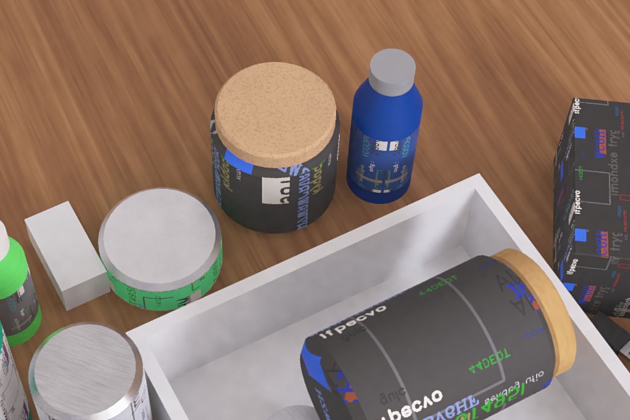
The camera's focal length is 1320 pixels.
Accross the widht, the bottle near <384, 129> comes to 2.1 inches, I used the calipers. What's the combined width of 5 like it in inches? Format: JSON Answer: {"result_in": 10.5}
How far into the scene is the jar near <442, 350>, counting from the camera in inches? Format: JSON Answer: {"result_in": 33.8}
